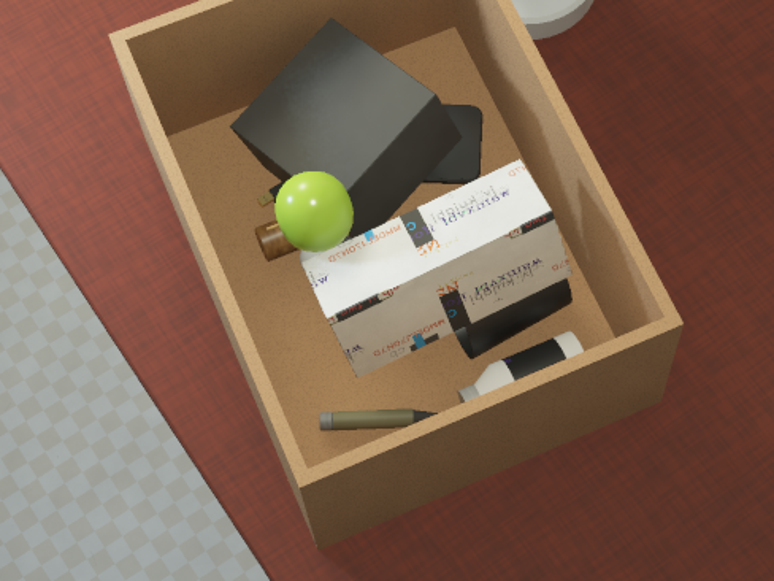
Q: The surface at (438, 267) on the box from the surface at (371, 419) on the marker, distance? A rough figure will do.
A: Approx. 17 centimeters.
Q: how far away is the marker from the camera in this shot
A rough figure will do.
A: Approx. 143 centimeters.
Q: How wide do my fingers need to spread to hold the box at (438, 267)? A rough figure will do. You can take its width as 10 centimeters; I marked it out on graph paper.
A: 10 centimeters.
